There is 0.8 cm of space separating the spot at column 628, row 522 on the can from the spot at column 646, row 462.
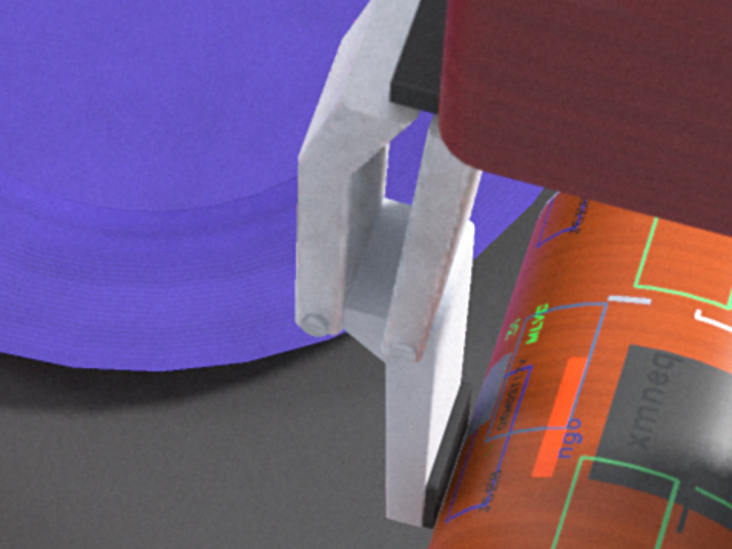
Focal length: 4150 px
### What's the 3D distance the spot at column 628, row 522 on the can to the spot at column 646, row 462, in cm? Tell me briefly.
I get 0.8 cm.

